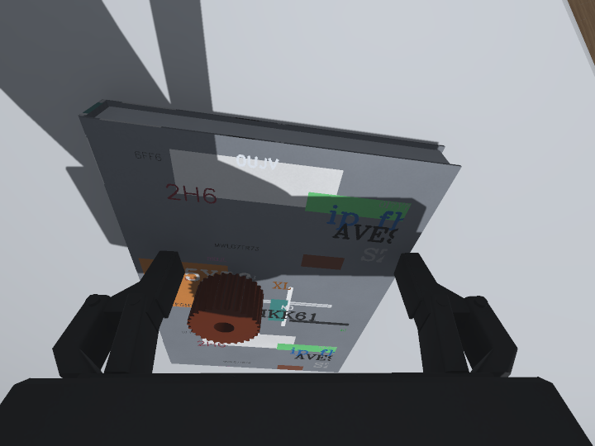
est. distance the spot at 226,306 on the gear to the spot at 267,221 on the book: 1.9 in
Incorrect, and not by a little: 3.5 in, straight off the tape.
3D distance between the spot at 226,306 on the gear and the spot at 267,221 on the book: 3.5 in
